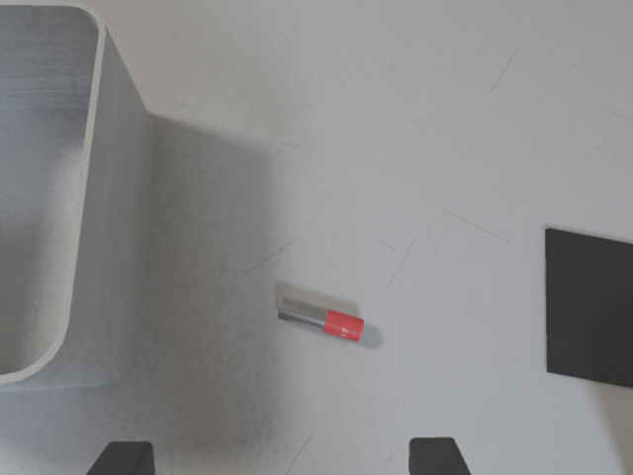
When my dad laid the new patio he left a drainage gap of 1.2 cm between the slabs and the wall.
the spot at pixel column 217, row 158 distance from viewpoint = 29.7 cm
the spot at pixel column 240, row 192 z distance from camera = 29 cm
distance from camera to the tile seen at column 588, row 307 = 27.7 cm
